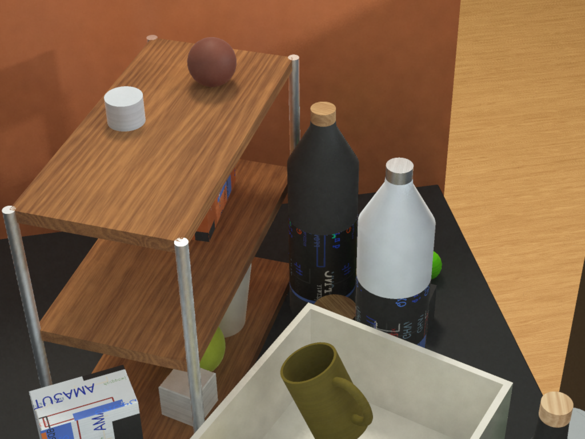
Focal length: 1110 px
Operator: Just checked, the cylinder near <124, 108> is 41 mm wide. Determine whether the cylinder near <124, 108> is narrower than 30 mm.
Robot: no
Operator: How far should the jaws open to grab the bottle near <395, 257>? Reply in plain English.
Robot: 85 mm
